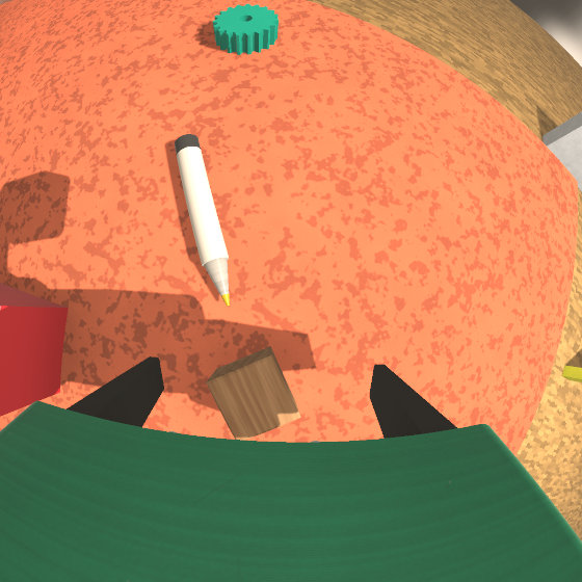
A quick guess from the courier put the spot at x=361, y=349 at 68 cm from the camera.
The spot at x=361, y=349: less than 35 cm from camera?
Yep.

